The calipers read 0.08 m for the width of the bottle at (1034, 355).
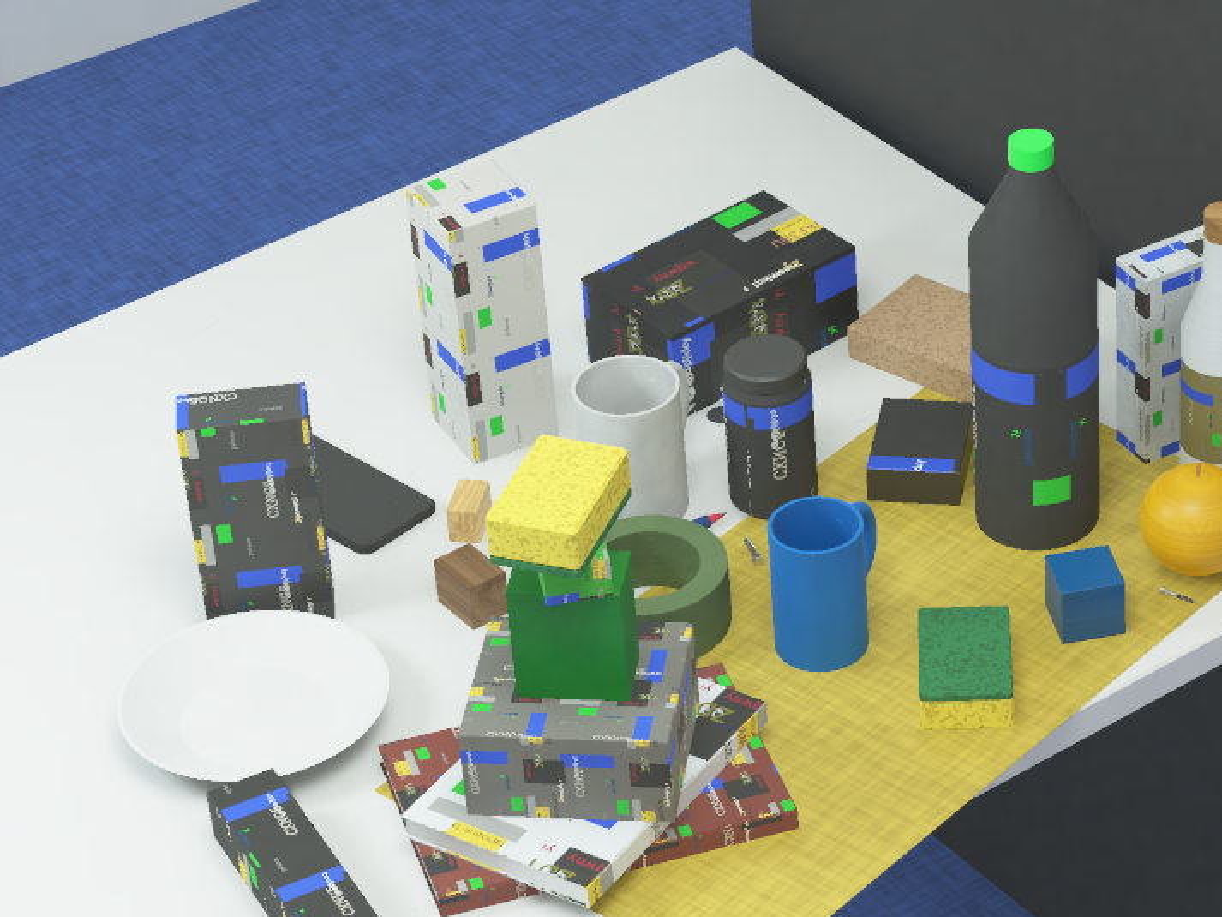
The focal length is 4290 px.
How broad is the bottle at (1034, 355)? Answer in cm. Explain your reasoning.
Real size = 8.0 cm, as given
No estimate is needed, so the answer is 8.0 cm.
